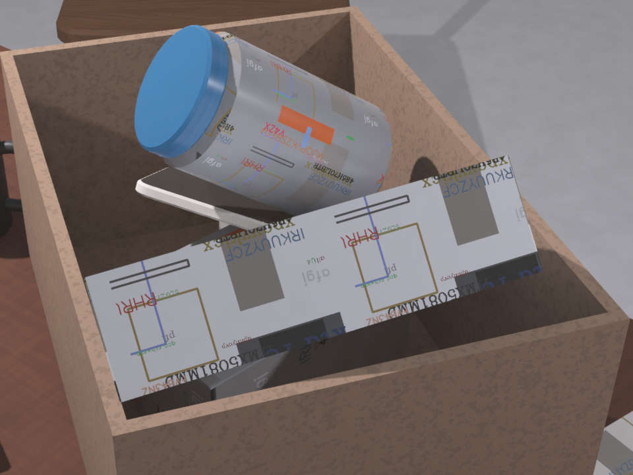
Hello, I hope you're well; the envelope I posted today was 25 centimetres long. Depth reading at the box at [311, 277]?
approx. 54.5 centimetres

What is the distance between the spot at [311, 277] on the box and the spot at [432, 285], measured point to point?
approx. 5.8 centimetres

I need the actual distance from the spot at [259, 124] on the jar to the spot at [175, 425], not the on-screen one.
approx. 21.7 centimetres

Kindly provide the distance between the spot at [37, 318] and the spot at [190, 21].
approx. 98 centimetres

